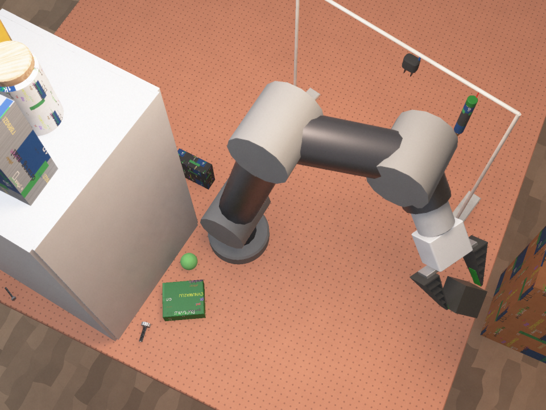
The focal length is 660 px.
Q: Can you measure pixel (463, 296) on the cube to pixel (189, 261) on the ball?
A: The Euclidean distance from pixel (463, 296) on the cube to pixel (189, 261) on the ball measures 21.9 inches.
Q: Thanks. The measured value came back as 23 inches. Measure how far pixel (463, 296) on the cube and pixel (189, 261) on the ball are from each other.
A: Going straight from pixel (463, 296) on the cube to pixel (189, 261) on the ball covers 23 inches.
